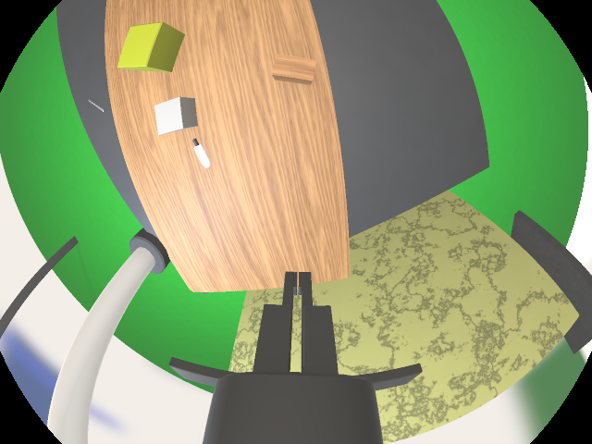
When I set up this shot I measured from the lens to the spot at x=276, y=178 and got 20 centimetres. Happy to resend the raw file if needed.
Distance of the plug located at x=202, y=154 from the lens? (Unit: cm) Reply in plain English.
The depth of the plug located at x=202, y=154 is 17.8 cm.

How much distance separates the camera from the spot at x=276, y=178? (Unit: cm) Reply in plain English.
The camera is separated from the spot at x=276, y=178 by 20 cm.

